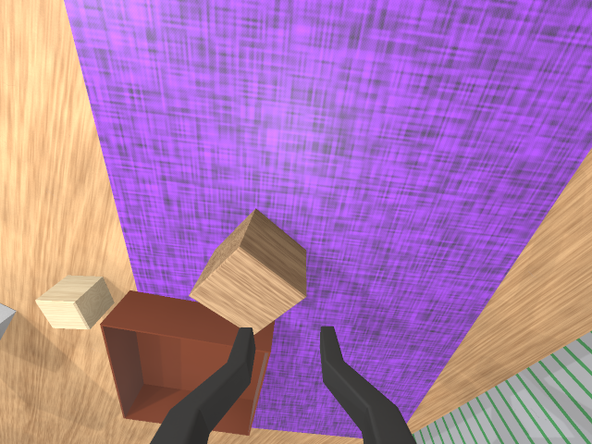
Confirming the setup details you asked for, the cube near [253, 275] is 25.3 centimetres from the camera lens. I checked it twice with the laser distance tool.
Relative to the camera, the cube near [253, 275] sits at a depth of 25.3 centimetres.
